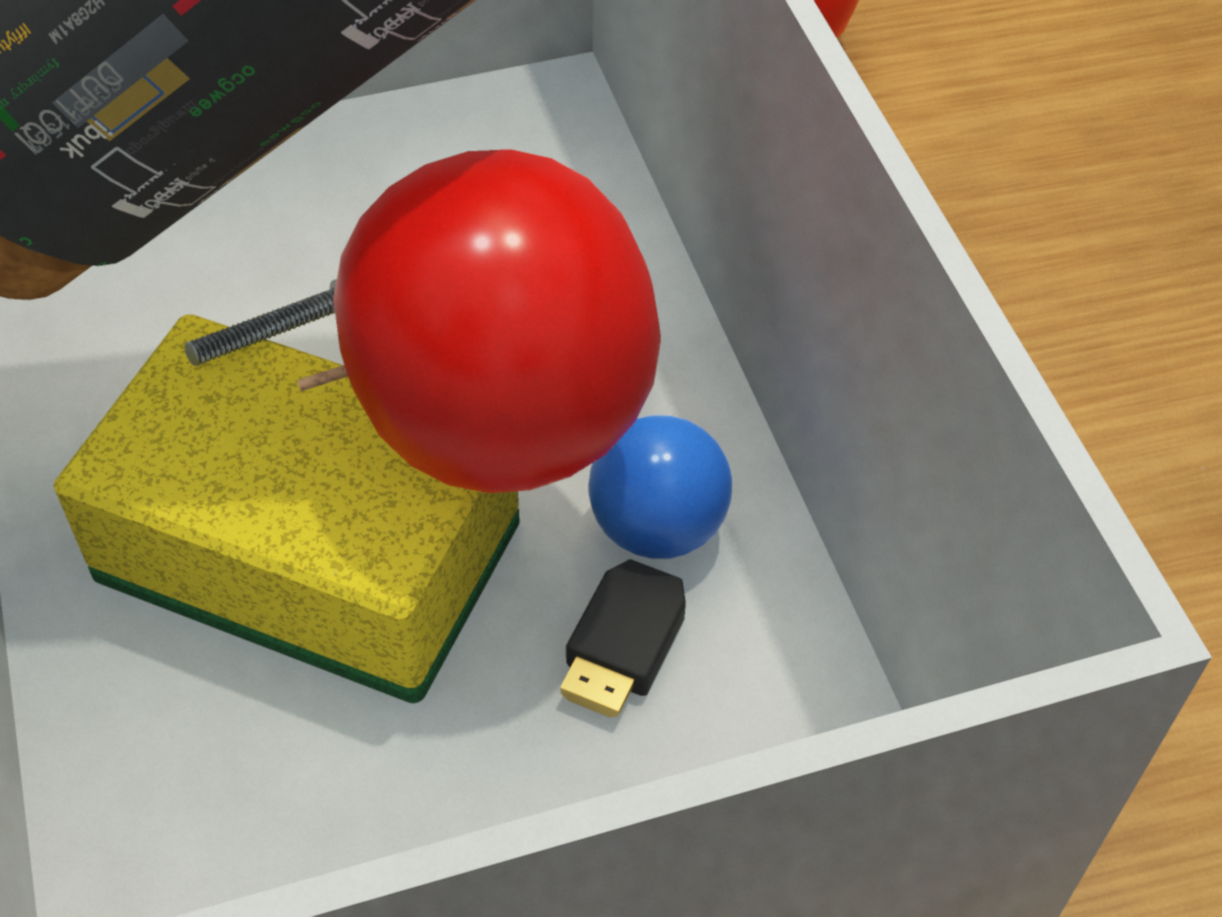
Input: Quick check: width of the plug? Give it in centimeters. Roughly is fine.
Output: 2 cm
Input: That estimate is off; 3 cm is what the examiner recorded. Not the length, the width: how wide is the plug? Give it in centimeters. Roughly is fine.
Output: 3 cm
